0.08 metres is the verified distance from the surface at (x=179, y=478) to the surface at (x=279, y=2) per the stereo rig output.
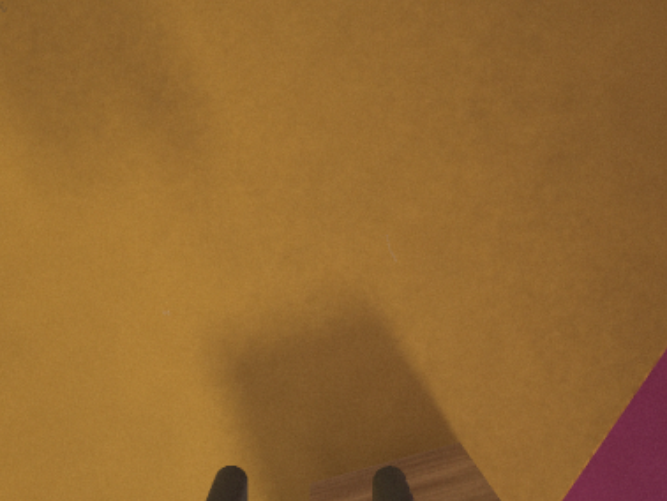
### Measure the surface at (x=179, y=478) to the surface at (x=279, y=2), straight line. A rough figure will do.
0.08 metres

